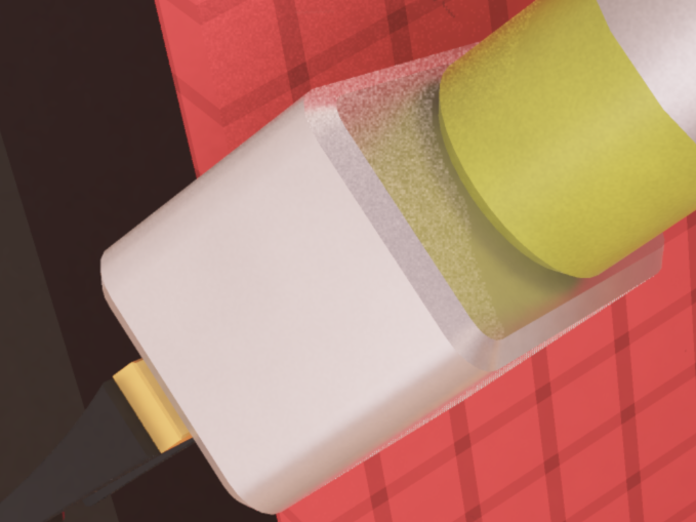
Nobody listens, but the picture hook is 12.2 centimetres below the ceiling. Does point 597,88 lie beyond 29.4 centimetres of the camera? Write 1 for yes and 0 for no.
1
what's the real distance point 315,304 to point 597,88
6 centimetres
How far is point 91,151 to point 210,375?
103.9 centimetres
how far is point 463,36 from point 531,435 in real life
14.2 centimetres
